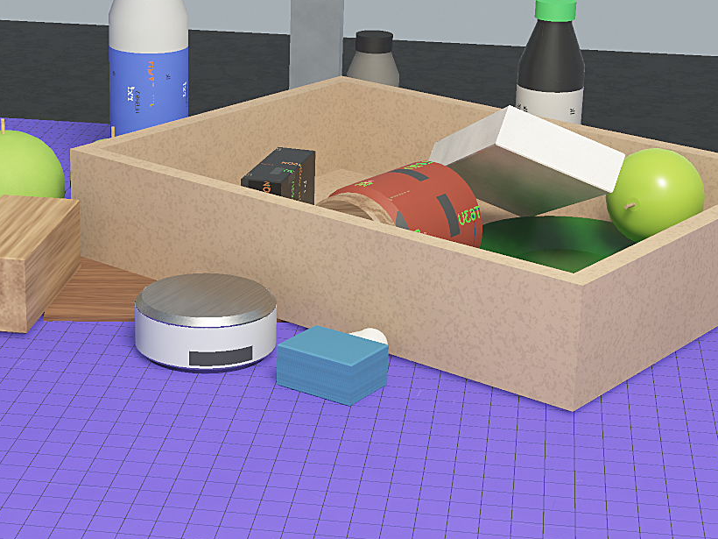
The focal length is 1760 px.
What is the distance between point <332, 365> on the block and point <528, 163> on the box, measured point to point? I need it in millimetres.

Straight-line distance, point <332, 365> on the block to point <528, 163> on the box: 216 mm.

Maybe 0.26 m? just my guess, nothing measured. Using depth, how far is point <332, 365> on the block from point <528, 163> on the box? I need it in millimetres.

Taking depth into account, point <332, 365> on the block and point <528, 163> on the box are 216 mm apart.

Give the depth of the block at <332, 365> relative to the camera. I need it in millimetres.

Measured from the camera, the block at <332, 365> is 990 mm away.

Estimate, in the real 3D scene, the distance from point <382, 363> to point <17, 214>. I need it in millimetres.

In the real scene, point <382, 363> and point <17, 214> are separated by 280 mm, point to point.

